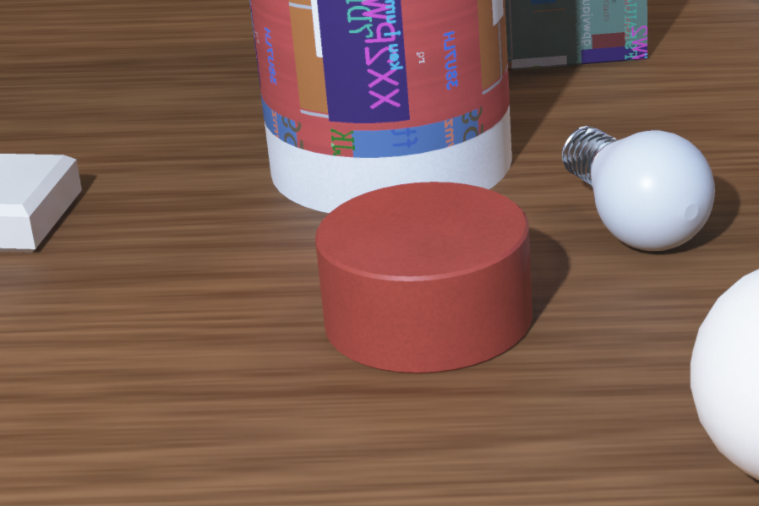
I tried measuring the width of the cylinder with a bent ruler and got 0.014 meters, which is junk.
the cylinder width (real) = 0.042 meters.
